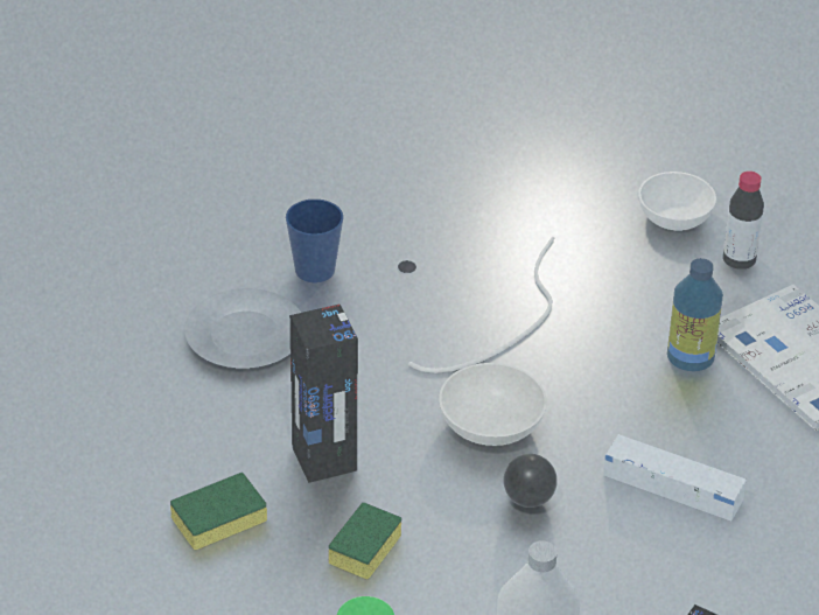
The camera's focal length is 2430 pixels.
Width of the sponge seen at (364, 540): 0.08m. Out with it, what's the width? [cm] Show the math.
True span = 8.0 cm (given)
Answer: 8.0 cm
